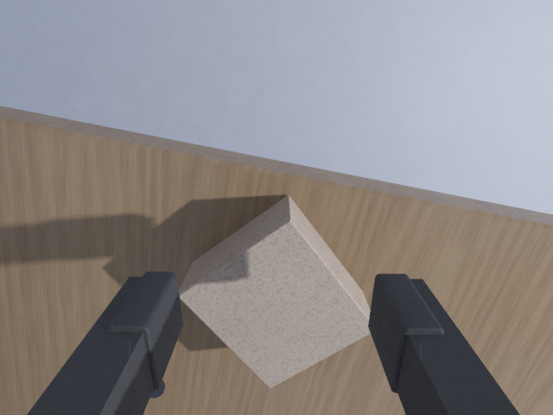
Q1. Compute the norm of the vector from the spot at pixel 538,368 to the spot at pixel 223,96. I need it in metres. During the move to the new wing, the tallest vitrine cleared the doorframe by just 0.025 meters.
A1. 0.756

